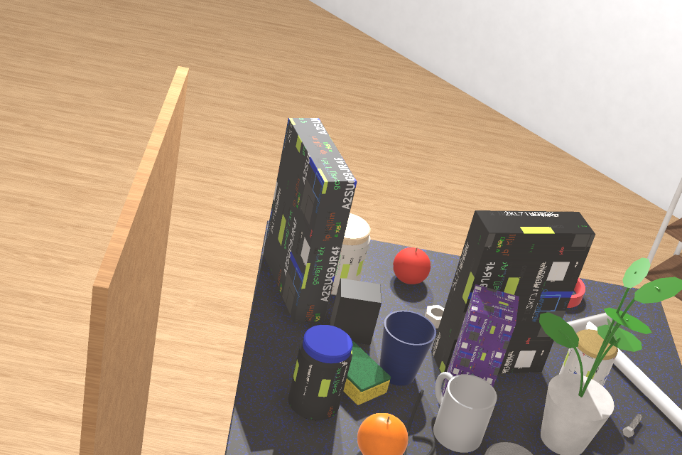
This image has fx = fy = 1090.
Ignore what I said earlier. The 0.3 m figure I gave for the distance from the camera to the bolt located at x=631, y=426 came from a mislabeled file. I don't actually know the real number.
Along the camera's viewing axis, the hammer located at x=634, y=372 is 1.89 m out.
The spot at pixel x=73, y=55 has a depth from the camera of 4.48 m.
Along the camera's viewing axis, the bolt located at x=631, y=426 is 1.79 m out.
